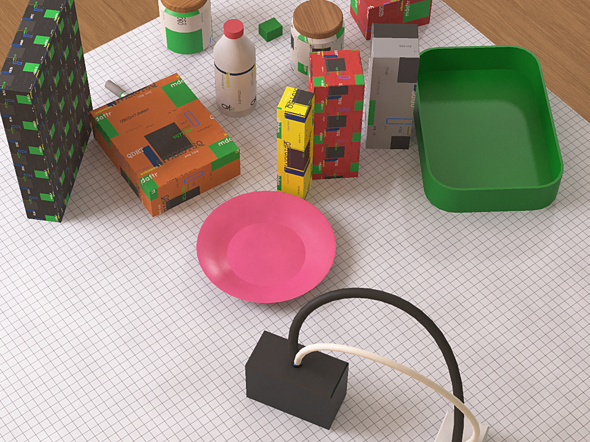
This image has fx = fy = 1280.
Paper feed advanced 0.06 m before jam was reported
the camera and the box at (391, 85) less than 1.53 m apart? No
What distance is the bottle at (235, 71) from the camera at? Around 1.94 m
